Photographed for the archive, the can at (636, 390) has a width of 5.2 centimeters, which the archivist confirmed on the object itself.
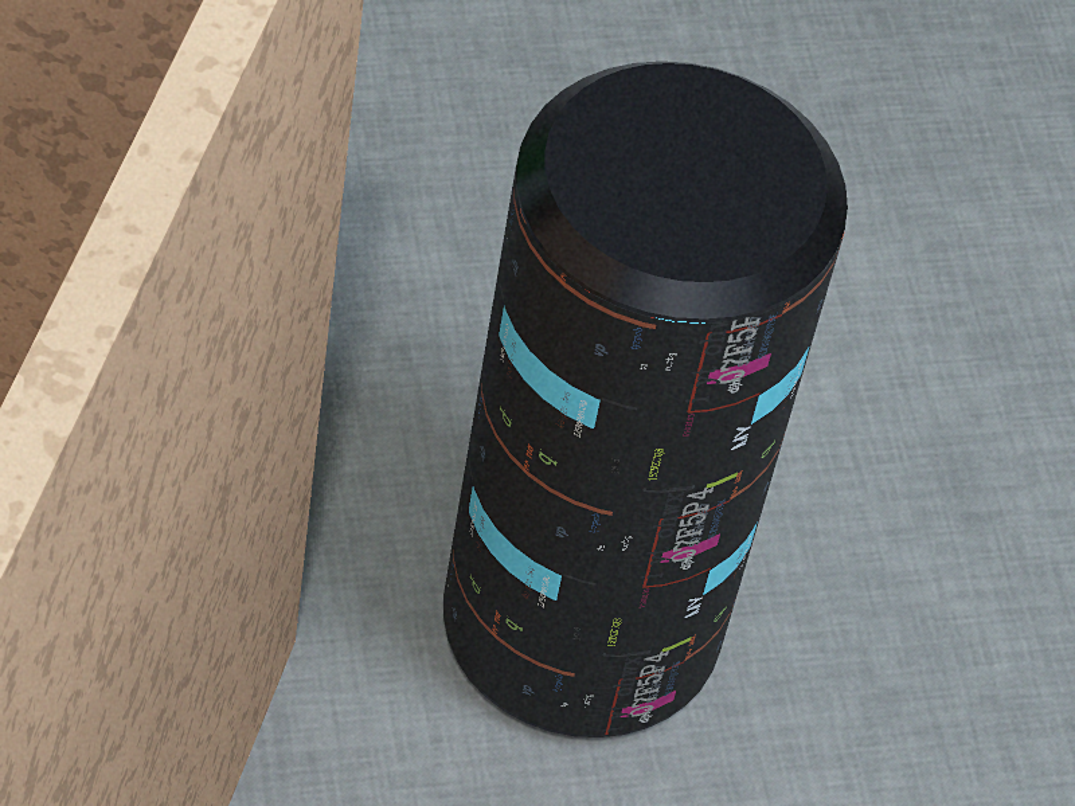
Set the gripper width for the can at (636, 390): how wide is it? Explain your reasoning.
Real size = 5.2 cm (from the question)
Answer: 5.2 cm
